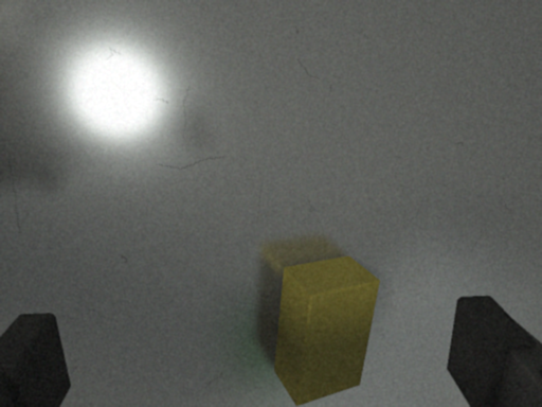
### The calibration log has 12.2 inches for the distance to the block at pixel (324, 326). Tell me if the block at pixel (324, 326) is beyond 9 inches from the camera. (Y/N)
Y

